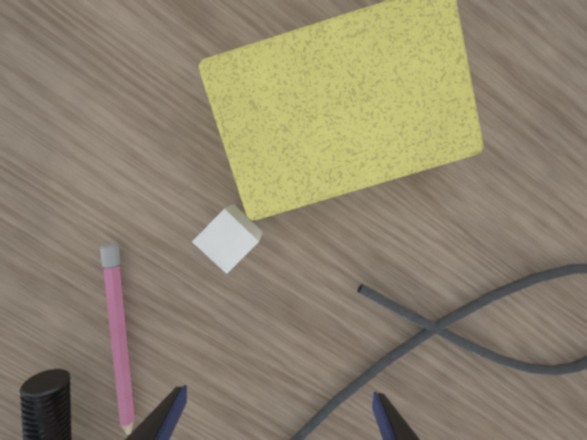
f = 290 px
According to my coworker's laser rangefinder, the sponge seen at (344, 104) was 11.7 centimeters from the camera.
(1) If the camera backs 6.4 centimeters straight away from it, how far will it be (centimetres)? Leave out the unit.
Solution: 18.1
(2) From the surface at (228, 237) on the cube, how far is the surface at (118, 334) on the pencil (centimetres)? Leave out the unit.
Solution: 8.5
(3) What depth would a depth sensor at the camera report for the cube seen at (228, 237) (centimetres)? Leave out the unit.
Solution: 13.4
